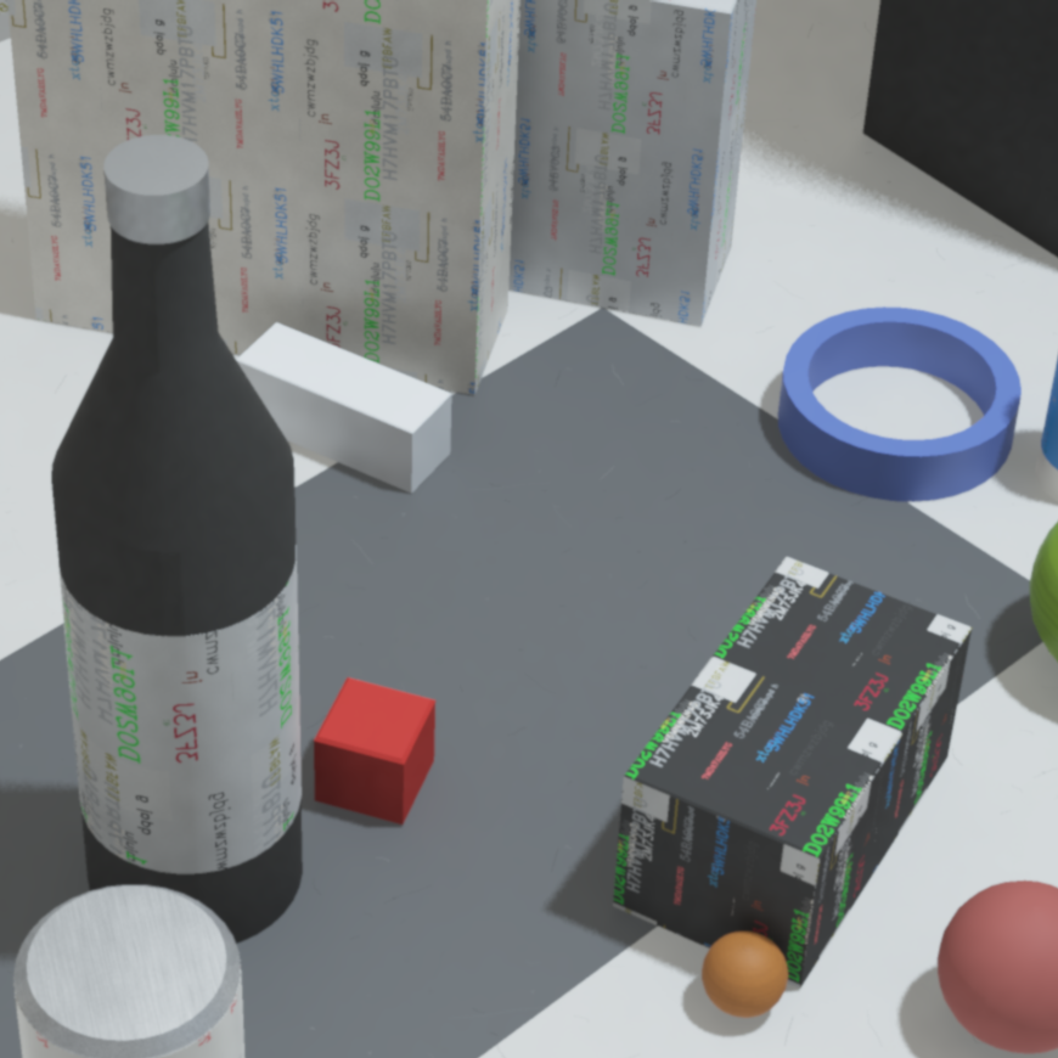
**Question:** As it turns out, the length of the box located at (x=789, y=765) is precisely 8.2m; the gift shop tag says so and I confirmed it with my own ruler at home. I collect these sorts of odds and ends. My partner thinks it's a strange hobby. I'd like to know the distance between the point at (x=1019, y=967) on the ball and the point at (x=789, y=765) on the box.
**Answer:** roughly 0.101m

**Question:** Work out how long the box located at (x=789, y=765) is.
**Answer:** Roughly 0.143m. The 8.2m figure must have the wrong number or unit.

